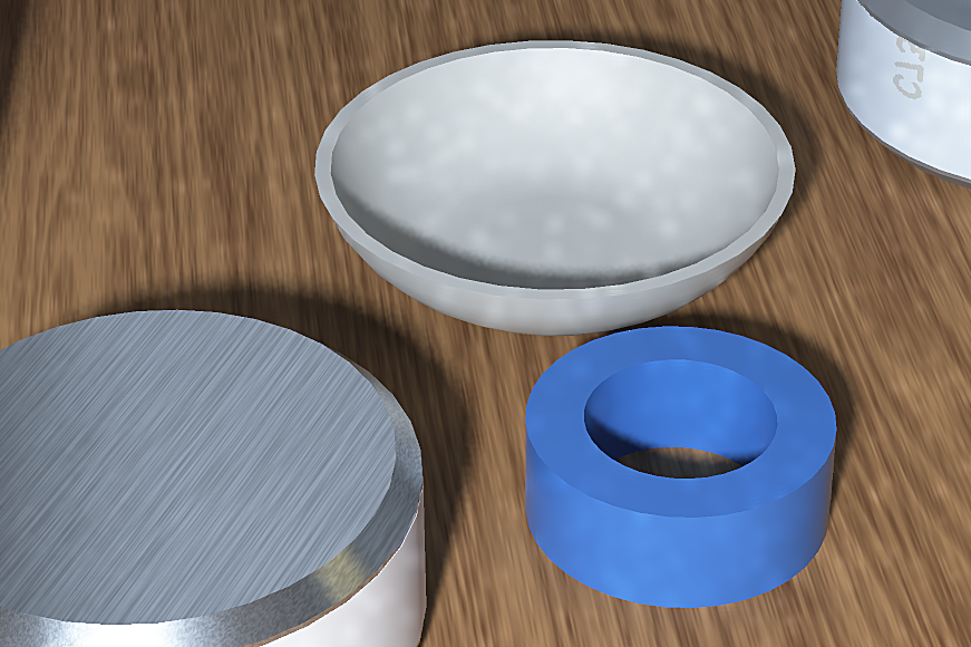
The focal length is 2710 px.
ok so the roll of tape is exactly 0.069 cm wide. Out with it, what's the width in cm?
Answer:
I think there's been a mix-up: it looks like 5 cm, not 0.069 cm.
